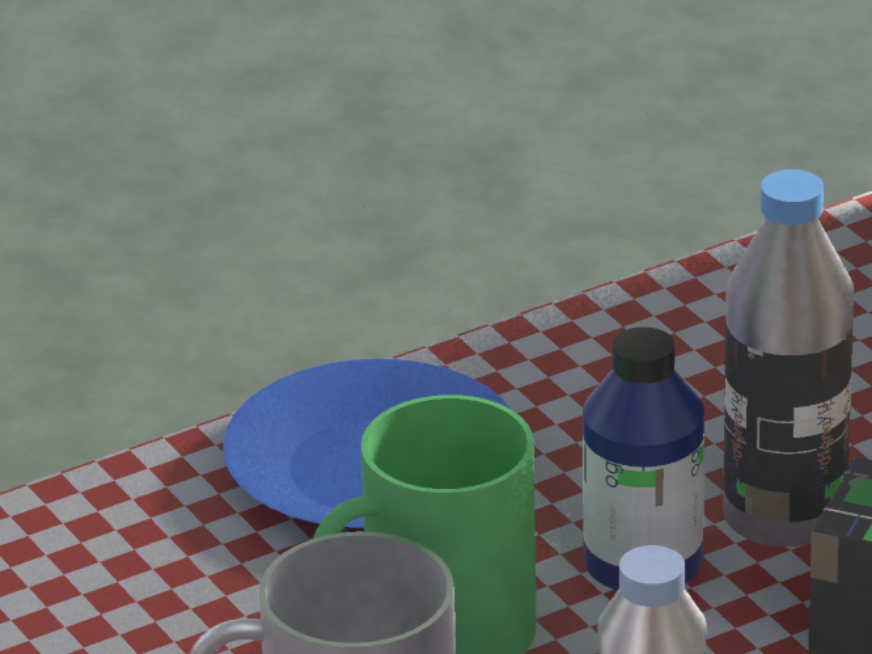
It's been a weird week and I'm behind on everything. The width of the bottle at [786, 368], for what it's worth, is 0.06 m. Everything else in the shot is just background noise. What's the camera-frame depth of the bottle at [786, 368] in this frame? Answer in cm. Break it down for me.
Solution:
Actual span ≈ 6.0 cm (as stated)
Edge pixels: (726, 356), (852, 358)
Apparent span = √((852 - 726)² + (358 - 356)²) = 126 px
Focal length ≈ 4860 px
Distance = focal length · actual span / apparent span = 4860 · 6.0 / 126 = 231.4 cm
